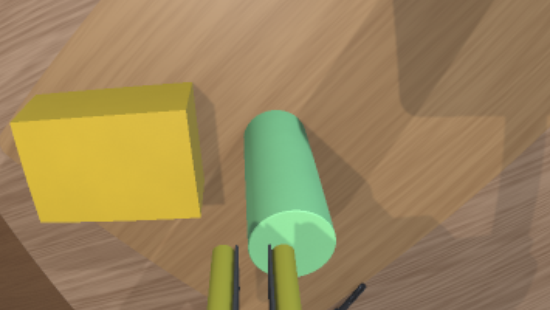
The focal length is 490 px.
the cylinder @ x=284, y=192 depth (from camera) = 180 millimeters.
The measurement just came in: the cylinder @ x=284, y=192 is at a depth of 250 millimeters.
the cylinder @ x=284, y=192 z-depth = 250 millimeters.
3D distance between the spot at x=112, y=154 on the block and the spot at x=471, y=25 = 262 millimeters.
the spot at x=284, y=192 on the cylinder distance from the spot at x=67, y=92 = 179 millimeters.
